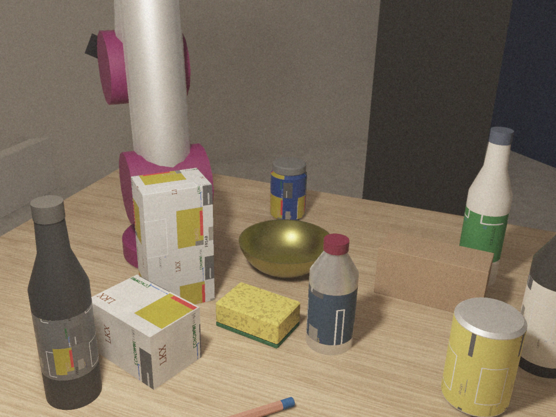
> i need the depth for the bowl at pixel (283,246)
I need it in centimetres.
about 98 centimetres
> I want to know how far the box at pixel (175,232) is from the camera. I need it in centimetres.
about 78 centimetres
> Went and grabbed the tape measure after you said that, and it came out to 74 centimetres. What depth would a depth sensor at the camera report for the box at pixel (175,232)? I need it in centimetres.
74 centimetres
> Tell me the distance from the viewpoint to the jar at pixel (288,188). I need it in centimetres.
about 99 centimetres
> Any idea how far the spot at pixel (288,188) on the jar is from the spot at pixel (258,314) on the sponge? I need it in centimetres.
about 32 centimetres
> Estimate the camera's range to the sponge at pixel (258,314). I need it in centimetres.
about 72 centimetres
